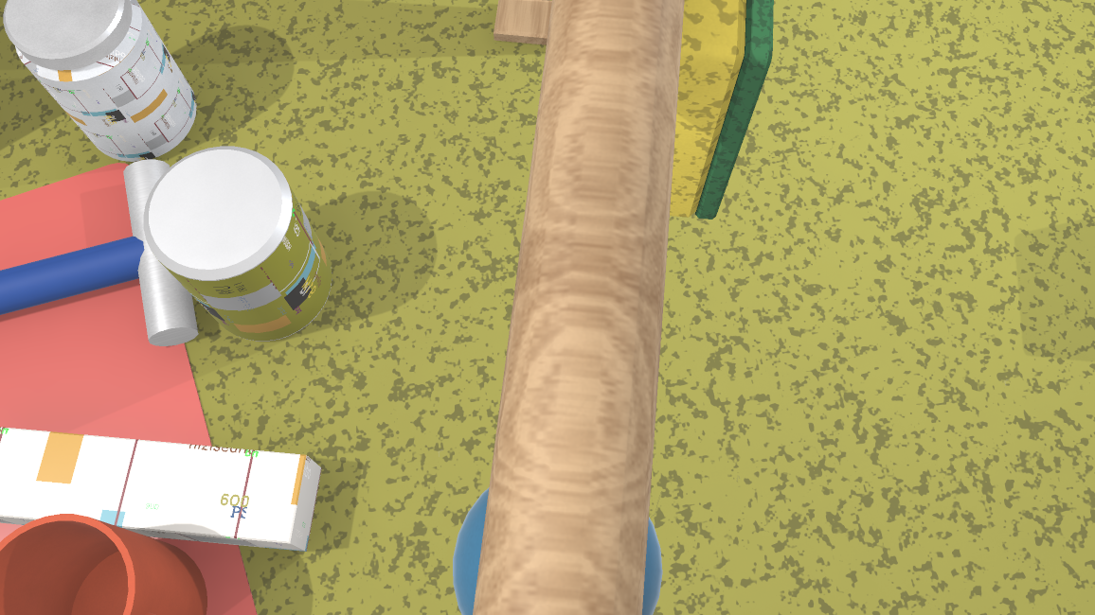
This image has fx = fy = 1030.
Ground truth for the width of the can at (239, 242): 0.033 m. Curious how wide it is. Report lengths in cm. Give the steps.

True size = 3.3 cm, as given
Answer: 3.3 cm
